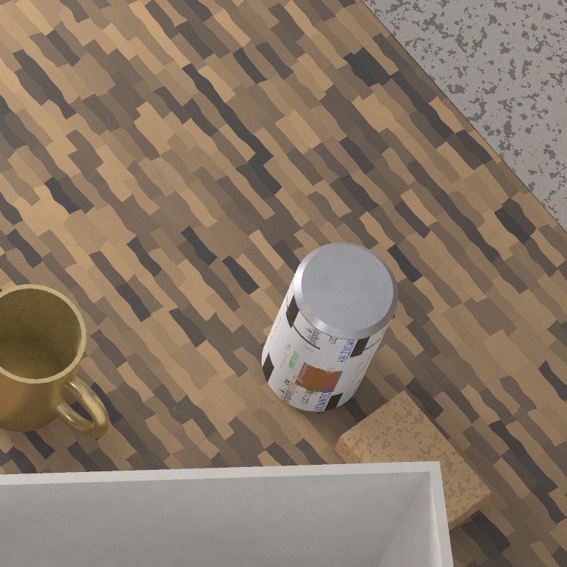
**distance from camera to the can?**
About 2.5 m.

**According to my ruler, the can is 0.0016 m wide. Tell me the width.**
That 0.0016 m doesn't fit this picture. I'd estimate 0.07 m.

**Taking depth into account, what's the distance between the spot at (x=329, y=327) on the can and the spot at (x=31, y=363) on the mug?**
That's roughly 0.21 m.

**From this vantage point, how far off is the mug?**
About 2.59 m from the camera.

